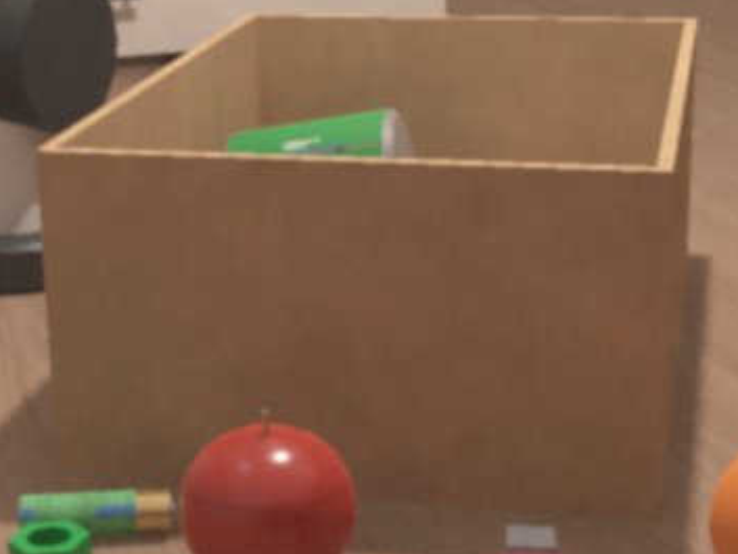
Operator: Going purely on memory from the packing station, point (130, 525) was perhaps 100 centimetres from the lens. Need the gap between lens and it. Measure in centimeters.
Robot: ~83.3 centimetres
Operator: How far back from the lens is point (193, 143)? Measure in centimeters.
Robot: ~109.3 centimetres
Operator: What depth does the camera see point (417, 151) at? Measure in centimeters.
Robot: ~123.1 centimetres
